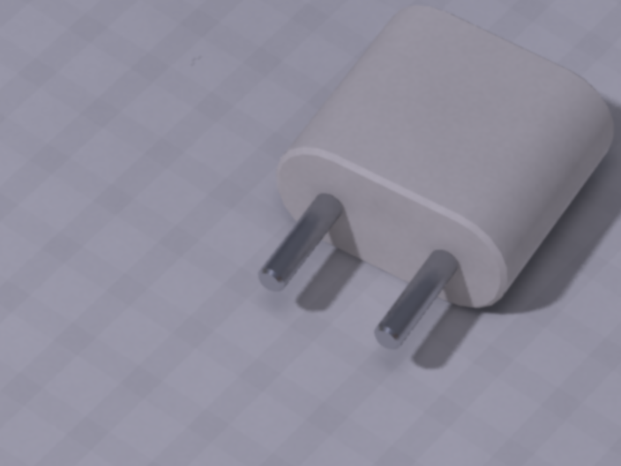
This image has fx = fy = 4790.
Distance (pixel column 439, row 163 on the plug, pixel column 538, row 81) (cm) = 2.2
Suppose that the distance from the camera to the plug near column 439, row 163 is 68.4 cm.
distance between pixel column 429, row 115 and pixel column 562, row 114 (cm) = 2
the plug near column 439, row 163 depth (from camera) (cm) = 68.4
